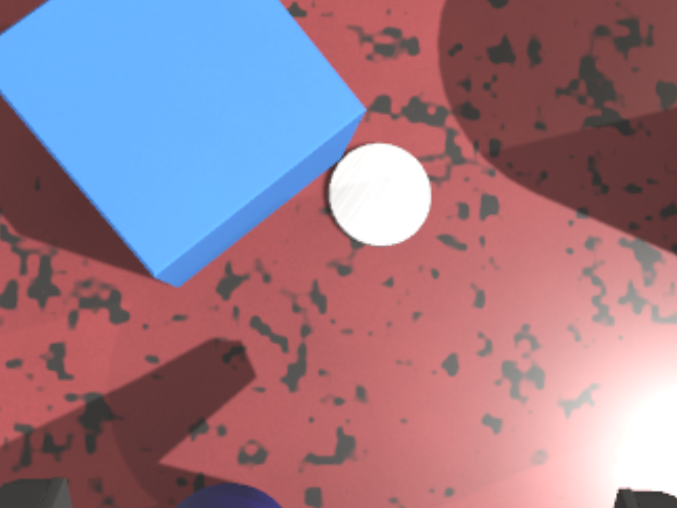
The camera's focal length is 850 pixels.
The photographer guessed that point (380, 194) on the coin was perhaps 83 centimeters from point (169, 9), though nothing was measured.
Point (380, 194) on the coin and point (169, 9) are 7 centimeters apart.
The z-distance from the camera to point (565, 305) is 20 centimeters.
